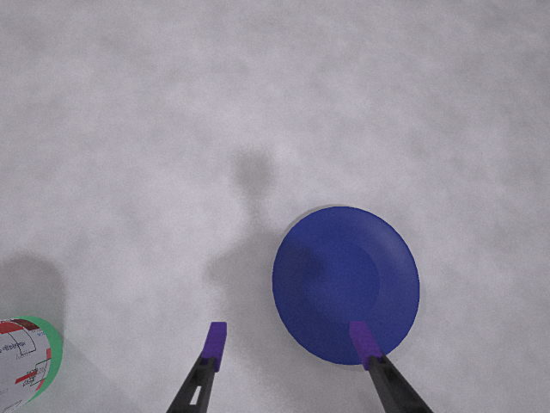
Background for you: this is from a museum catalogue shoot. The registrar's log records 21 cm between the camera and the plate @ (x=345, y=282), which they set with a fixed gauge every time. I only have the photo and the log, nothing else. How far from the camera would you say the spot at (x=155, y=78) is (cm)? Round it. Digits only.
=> 24
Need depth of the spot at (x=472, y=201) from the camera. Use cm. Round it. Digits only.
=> 24
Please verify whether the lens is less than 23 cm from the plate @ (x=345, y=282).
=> yes
